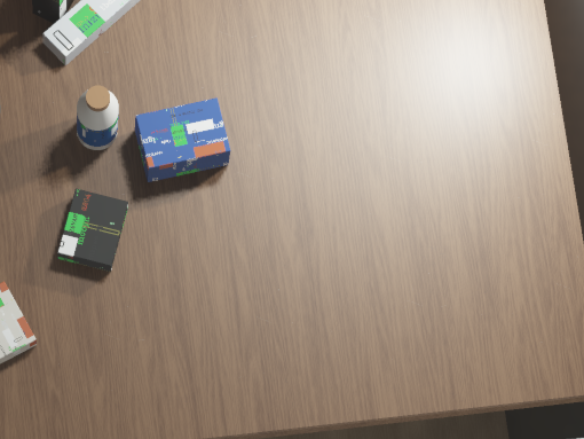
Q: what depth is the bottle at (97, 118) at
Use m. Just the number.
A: 4.11
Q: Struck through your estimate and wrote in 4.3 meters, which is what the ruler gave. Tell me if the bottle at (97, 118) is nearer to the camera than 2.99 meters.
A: no
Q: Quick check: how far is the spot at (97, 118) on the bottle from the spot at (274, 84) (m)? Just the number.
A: 0.28
